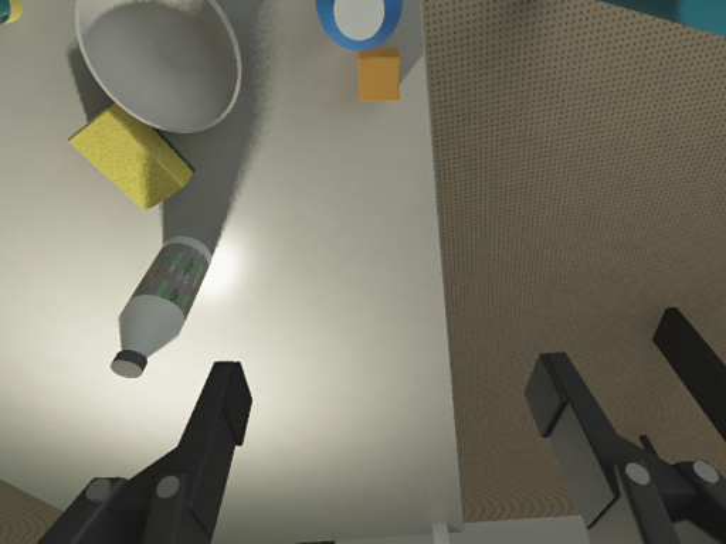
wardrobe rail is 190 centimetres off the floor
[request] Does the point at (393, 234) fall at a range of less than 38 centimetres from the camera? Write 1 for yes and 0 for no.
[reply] 0
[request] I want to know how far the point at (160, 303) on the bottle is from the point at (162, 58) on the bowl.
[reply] 24.2 centimetres
